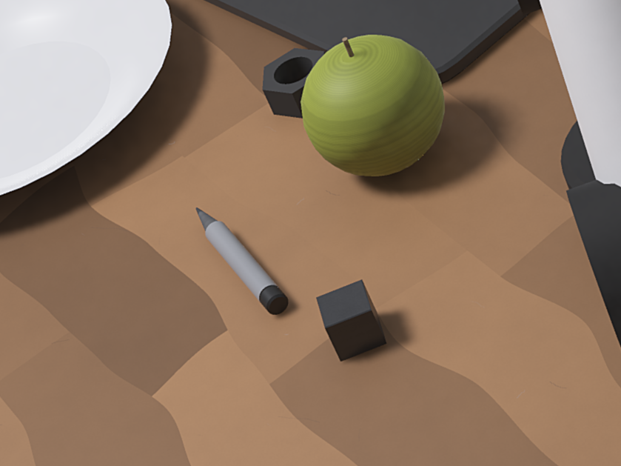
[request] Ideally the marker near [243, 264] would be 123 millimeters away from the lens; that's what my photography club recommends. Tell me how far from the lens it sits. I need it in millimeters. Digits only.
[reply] 1240
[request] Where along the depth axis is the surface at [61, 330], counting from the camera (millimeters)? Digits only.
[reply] 1268
